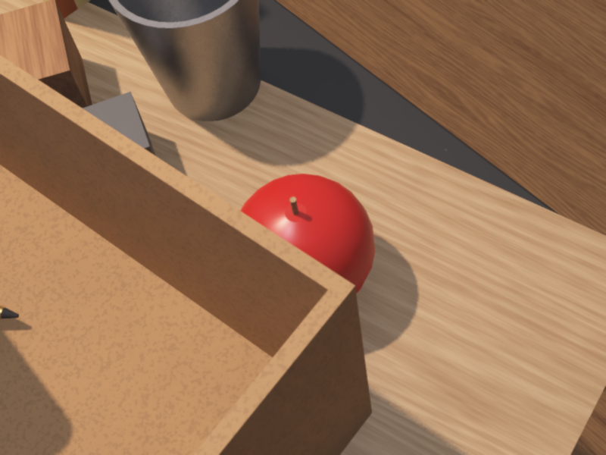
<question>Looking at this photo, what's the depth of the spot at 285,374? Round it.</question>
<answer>31 cm.</answer>
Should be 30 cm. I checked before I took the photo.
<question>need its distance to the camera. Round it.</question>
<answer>30 cm.</answer>
